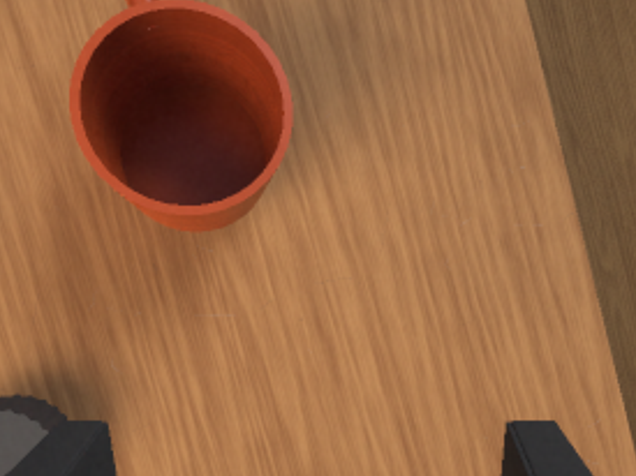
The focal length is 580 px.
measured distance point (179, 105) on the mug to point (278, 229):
0.071 metres
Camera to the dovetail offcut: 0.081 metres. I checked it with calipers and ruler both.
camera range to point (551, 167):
0.304 metres
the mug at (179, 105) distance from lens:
0.27 metres
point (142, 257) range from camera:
0.267 metres
